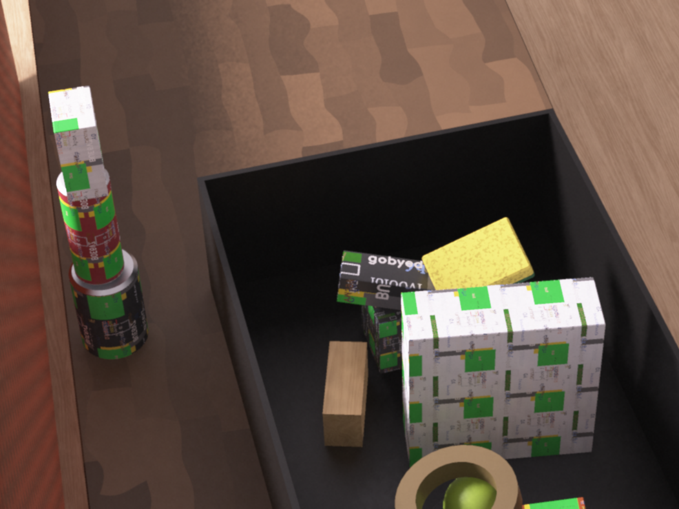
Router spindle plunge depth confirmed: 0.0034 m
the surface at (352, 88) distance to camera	2.22 m
